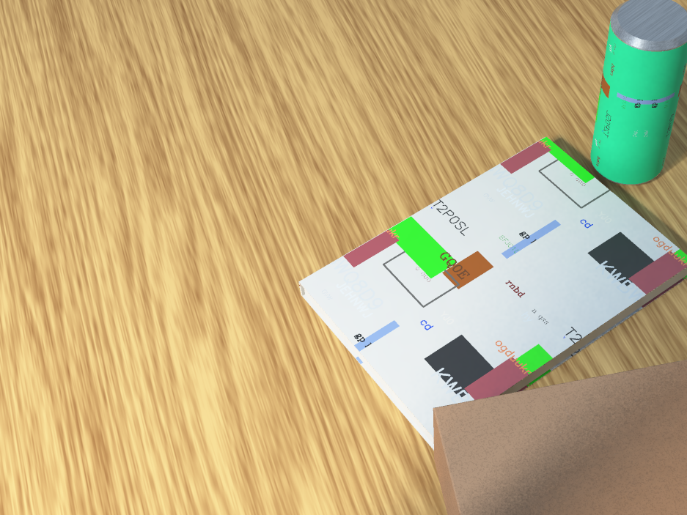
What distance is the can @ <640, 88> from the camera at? That's 693 millimetres.
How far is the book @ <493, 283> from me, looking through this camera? 706 millimetres.
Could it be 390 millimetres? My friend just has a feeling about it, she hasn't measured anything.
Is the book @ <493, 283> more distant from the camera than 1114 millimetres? No
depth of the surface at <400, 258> It's 725 millimetres away.
